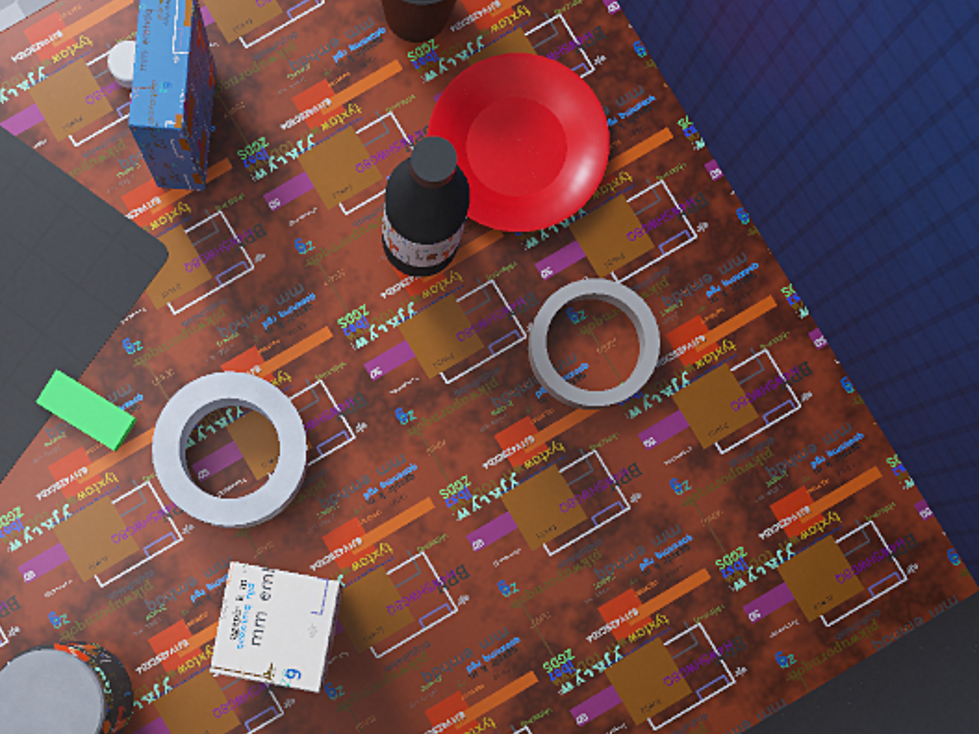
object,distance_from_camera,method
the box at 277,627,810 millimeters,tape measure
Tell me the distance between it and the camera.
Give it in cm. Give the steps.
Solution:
Distance from the camera ≈ 81.0 cm (from the question)
There's nothing to calculate: the depth is 81.0 cm.
